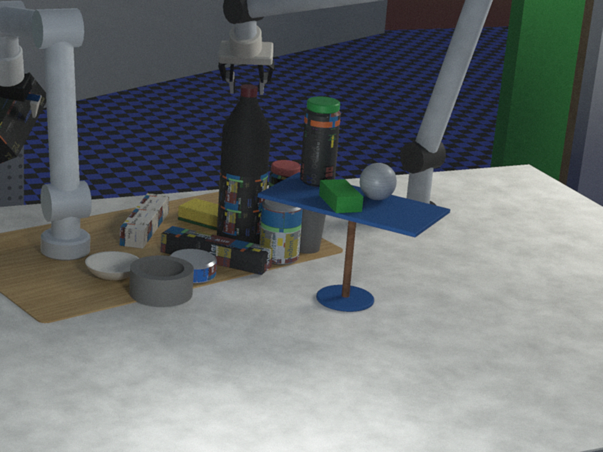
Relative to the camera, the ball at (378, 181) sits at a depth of 2.27 meters.
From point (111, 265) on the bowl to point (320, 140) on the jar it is 0.44 meters.
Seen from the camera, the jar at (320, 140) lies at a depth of 2.31 meters.
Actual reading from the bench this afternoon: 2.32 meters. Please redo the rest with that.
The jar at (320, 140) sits 2.32 meters from the camera.
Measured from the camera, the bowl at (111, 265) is 2.41 meters away.
